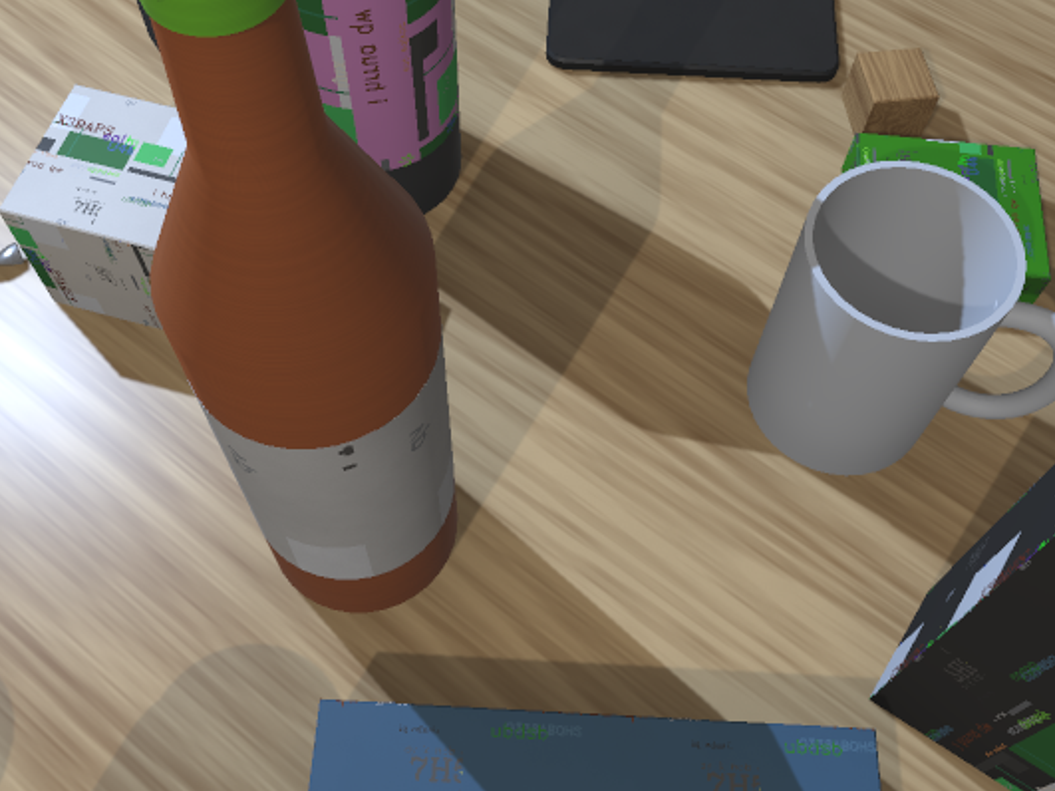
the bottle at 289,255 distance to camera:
274mm
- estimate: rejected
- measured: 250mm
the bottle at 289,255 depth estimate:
250mm
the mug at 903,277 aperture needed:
102mm
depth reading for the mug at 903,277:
438mm
